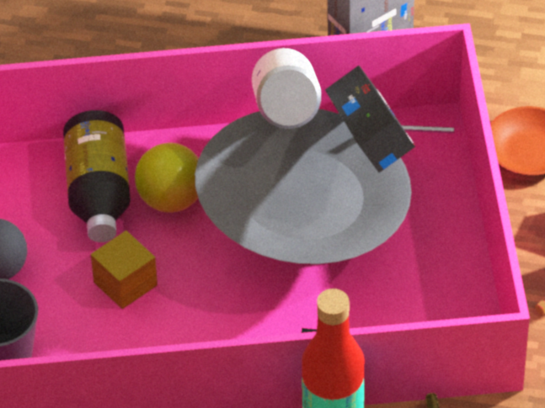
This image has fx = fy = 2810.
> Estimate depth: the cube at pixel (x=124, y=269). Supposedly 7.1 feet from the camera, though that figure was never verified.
9.5 feet
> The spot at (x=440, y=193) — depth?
9.9 feet
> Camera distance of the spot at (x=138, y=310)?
9.6 feet
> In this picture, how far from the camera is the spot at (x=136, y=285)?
9.6 feet
